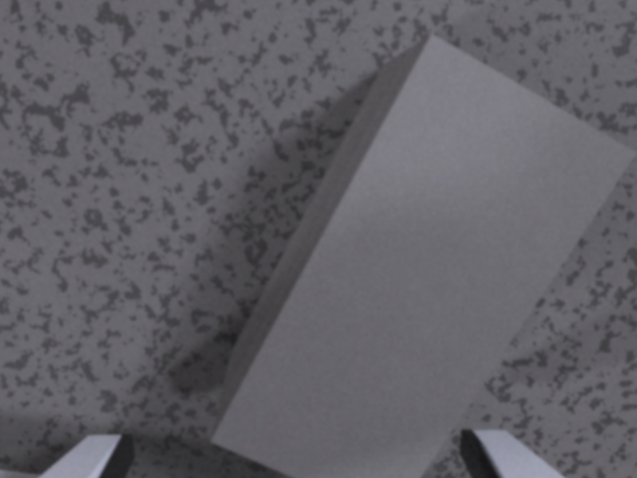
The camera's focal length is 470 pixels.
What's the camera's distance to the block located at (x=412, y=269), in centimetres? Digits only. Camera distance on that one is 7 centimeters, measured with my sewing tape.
7
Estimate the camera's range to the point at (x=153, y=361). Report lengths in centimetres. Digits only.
10.4
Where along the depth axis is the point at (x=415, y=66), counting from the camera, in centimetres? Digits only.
6.4
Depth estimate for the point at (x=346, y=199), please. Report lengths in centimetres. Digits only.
6.7
